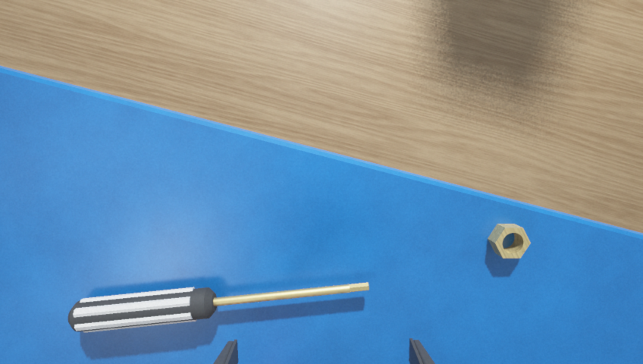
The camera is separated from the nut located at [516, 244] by 7.6 inches.
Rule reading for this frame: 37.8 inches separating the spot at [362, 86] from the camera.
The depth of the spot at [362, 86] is 37.8 inches.
